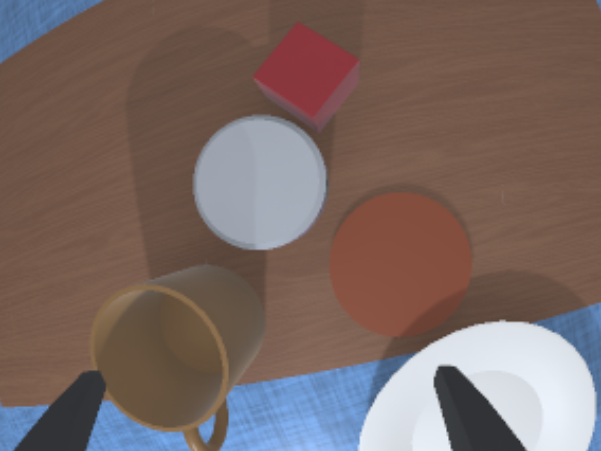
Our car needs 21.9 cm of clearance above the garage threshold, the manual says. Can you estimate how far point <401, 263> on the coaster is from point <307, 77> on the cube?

About 13.4 cm apart.

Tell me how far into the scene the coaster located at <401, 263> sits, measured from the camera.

The camera is 26.6 cm from the coaster located at <401, 263>.

